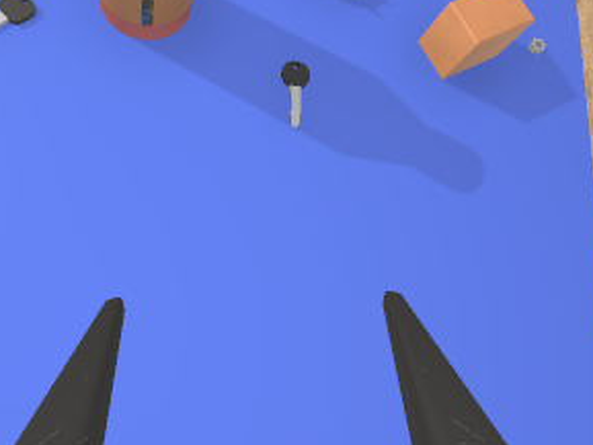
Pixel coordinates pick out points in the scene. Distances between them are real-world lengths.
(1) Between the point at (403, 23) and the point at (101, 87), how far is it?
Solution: 21.2cm
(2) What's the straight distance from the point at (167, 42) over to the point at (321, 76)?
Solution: 10.1cm
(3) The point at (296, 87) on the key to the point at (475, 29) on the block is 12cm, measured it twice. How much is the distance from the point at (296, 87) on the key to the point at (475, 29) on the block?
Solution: 12cm
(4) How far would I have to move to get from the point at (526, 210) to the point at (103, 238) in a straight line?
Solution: 28cm
